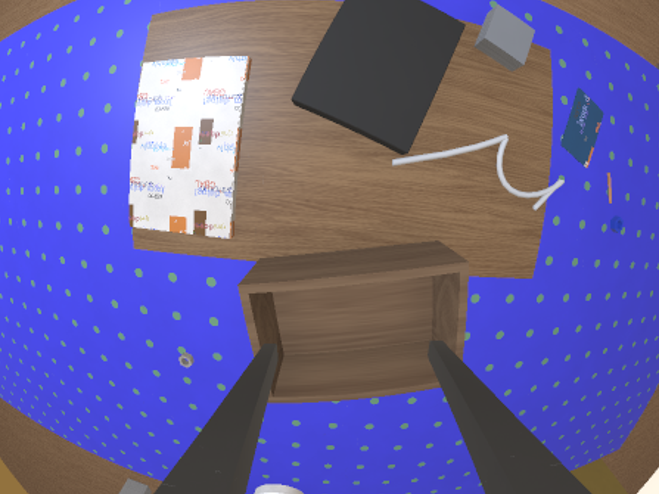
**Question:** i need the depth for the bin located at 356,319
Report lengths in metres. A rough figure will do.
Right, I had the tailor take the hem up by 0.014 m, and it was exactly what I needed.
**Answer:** 0.31

